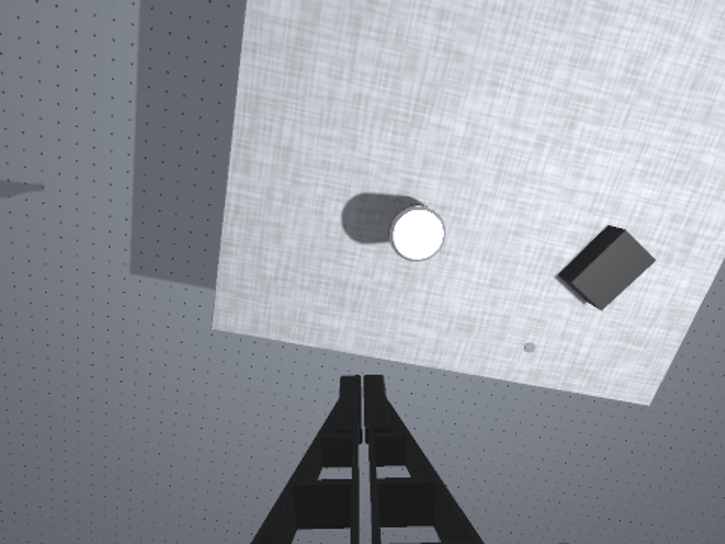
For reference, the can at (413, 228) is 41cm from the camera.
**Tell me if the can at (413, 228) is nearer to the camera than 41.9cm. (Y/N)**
Y

